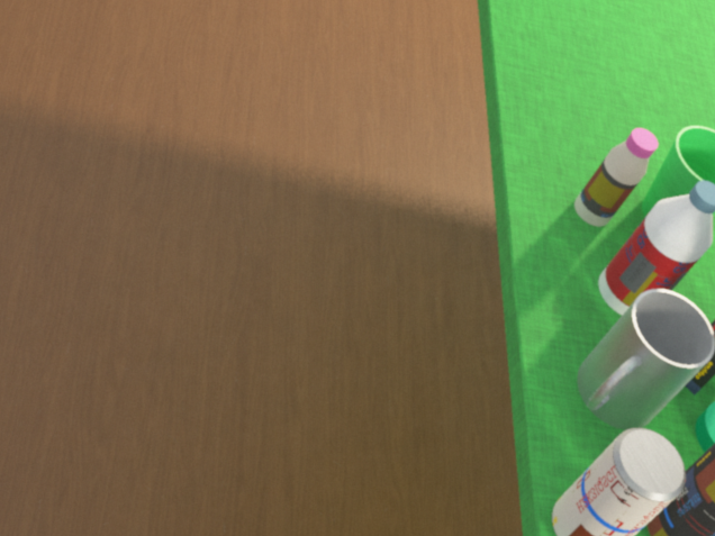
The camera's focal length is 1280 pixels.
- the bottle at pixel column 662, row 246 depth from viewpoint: 120 centimetres
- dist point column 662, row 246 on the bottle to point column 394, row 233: 108 centimetres
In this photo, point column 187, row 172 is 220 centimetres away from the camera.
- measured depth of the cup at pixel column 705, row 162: 138 centimetres
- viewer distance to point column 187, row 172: 220 centimetres
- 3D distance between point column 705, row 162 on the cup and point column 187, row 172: 106 centimetres
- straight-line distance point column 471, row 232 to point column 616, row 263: 107 centimetres
